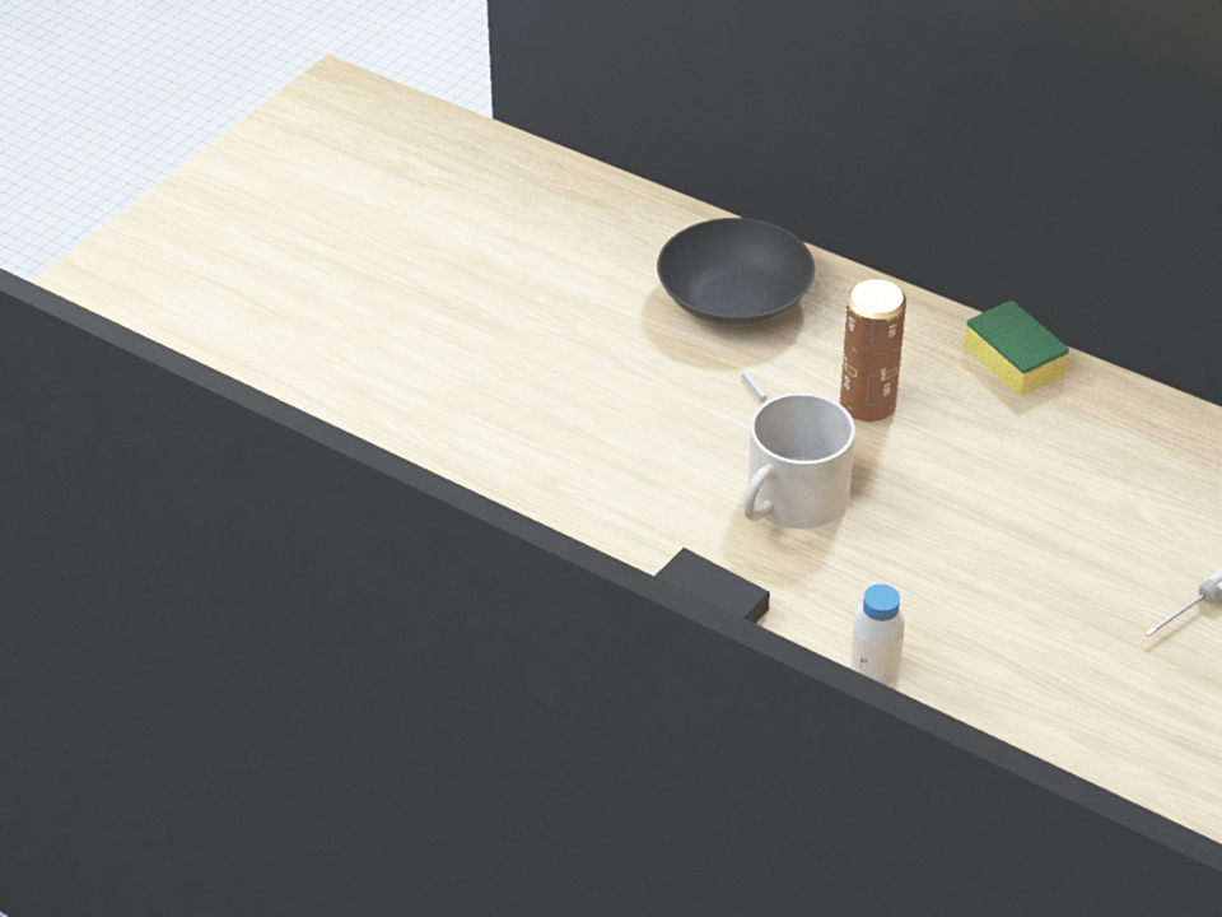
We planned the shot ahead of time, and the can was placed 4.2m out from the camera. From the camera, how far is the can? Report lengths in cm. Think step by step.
Depth ~ 420.0 cm, as given
There's nothing to calculate: the depth is 420.0 cm.
